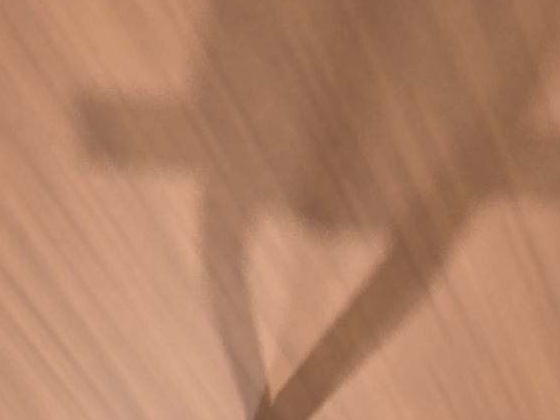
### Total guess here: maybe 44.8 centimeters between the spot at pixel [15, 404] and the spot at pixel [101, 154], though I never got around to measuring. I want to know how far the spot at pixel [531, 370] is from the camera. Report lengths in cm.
Somewhere near 12.9 centimeters.

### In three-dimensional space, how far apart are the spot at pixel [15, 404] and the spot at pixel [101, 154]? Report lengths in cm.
Roughly 7.6 centimeters.

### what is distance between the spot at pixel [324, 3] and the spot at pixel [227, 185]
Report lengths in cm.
Around 4.2 centimeters.

